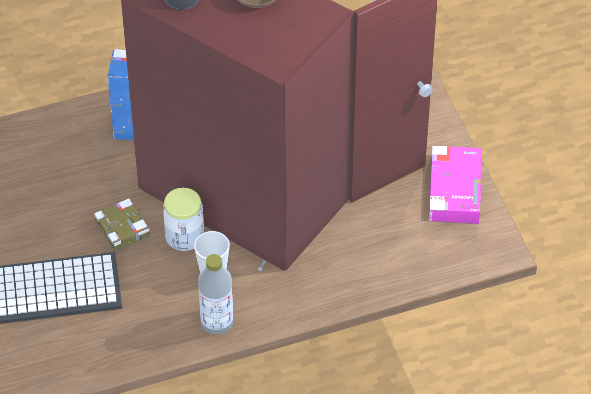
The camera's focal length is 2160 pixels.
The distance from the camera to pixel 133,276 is 4.17 m.
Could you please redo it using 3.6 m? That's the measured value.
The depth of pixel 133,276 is 3.6 m.
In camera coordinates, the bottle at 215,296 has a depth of 3.44 m.
